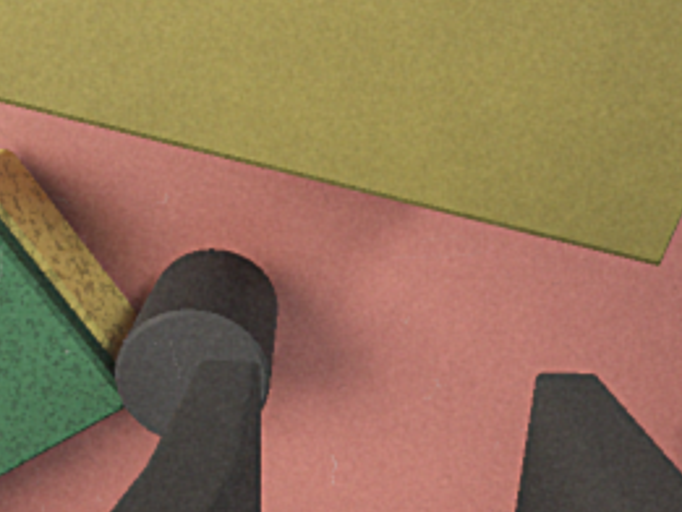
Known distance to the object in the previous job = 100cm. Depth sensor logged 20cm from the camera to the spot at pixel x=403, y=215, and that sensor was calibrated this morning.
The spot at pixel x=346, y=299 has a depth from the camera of 21cm.
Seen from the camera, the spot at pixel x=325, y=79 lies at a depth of 9.3cm.
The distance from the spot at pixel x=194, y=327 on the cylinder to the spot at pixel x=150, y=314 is 1.3cm.
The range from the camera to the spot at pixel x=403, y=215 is 20cm.
